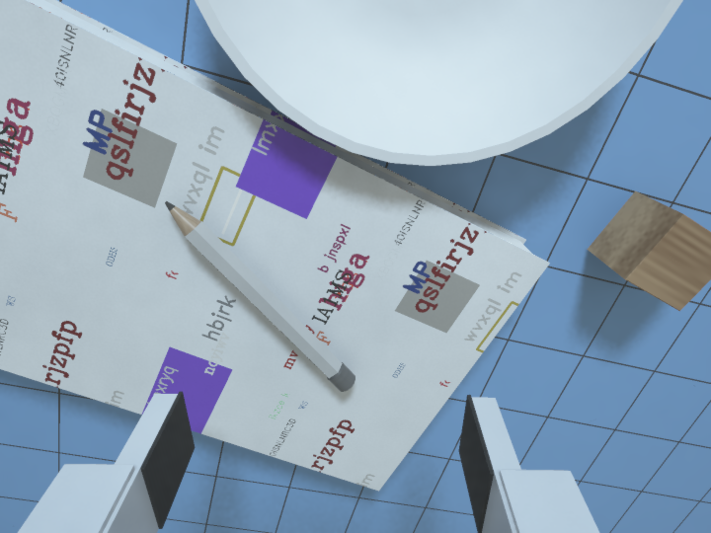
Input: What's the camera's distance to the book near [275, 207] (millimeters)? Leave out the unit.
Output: 148
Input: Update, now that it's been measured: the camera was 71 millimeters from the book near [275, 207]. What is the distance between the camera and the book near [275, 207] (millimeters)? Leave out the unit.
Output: 71
